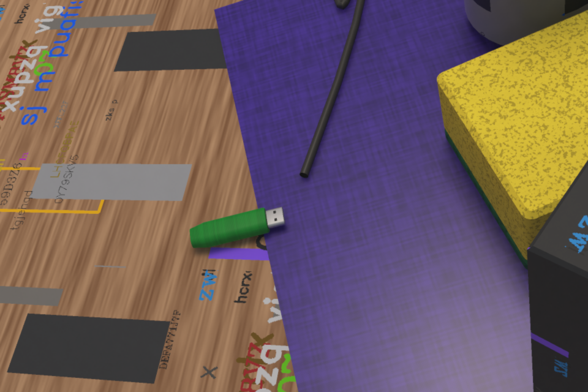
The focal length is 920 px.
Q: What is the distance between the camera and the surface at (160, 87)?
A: Approx. 42.4 centimeters.
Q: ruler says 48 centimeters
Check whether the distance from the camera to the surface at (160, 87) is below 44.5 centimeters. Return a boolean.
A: False
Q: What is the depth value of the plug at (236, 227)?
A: Approx. 40.8 centimeters.
